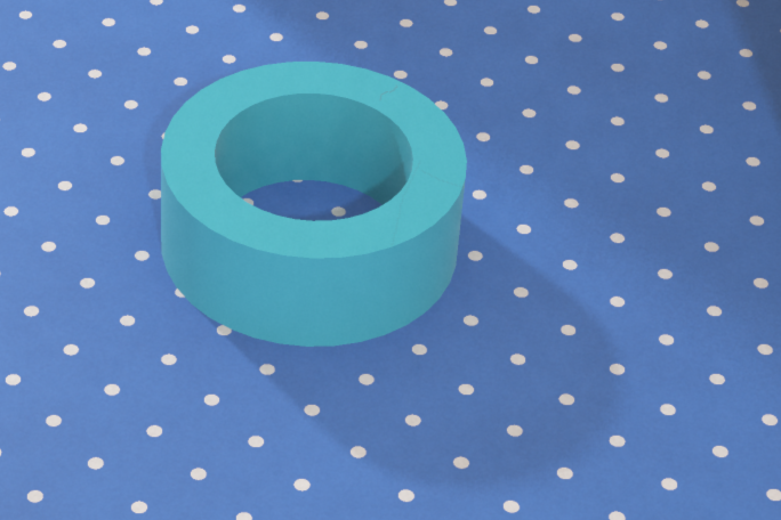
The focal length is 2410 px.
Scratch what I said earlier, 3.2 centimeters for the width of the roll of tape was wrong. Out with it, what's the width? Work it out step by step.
Depth ≈ 38.2 cm
Edges: (161, 204), (461, 204)
Apparent span = 461 - 161 = 300 px
Actual span = depth · apparent span / focal length = 38.2 · 300 / 2410 = 4.8 cm
